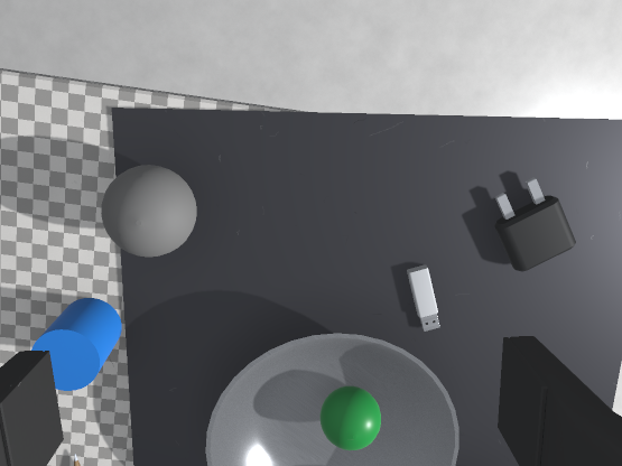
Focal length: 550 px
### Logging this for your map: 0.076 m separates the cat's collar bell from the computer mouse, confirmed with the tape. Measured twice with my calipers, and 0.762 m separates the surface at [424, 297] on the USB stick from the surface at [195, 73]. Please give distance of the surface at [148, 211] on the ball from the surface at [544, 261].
0.231 m

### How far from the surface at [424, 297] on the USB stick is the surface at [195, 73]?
0.762 m

